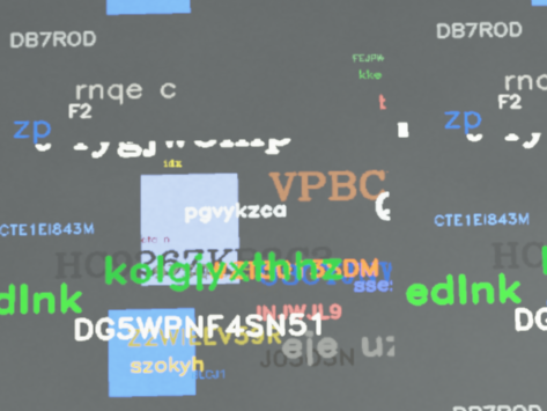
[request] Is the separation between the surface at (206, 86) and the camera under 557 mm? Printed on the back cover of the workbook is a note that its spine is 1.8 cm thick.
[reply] no
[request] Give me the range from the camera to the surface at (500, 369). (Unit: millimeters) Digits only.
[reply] 763
